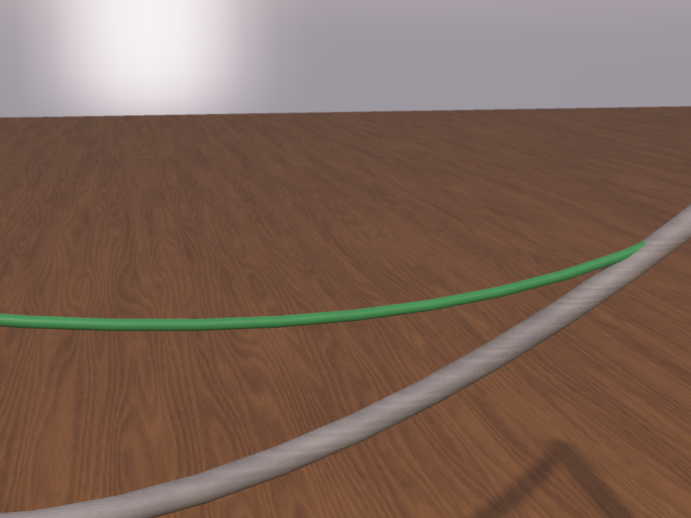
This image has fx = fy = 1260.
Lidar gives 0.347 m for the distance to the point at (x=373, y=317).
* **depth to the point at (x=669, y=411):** 0.934 m
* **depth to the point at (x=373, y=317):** 0.347 m
